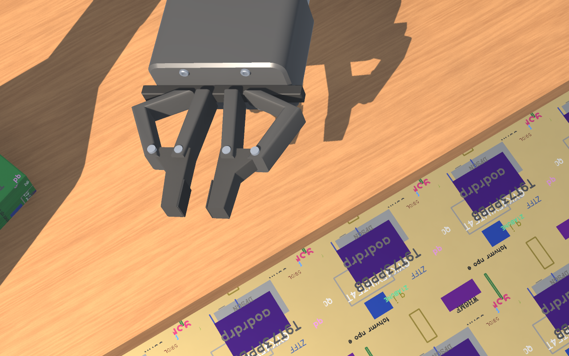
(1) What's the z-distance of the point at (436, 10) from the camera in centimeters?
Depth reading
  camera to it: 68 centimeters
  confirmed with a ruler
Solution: 68 centimeters
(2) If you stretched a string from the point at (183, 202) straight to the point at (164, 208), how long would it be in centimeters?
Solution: 1 centimeter
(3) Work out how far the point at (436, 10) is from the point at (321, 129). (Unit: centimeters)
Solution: 11.2 centimeters
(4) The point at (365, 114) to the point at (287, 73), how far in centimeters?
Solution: 12.4 centimeters
